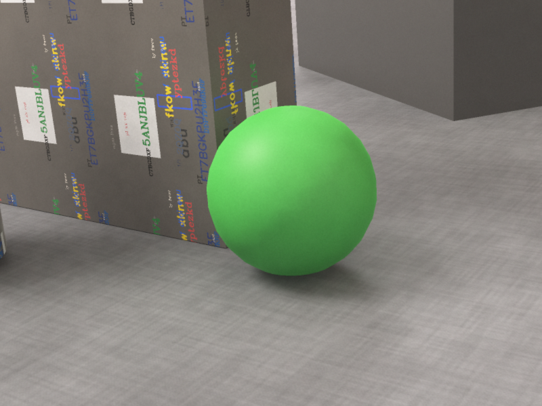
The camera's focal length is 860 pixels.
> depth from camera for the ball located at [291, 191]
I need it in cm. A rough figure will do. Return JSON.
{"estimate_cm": 31}
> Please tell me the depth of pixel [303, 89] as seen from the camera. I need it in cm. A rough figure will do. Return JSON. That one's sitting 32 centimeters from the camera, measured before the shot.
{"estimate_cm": 32}
